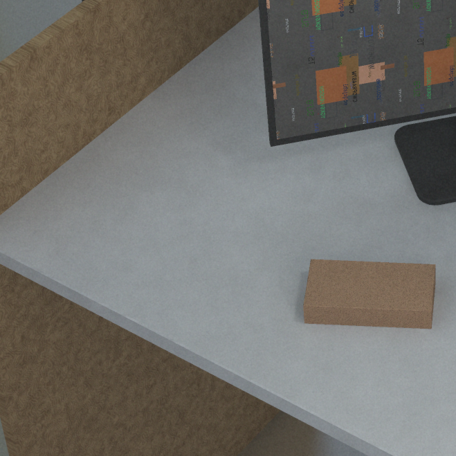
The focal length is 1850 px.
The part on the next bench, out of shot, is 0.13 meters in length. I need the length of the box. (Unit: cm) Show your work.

Distance from the camera ≈ 236.4 cm
Edges: (306, 291), (433, 296)
Span in pixels = √((433 - 306)² + (296 - 291)²) = 127 px
Actual span = distance from the camera · span in pixels / focal length = 236.4 · 127 / 1850 = 16.2 cm
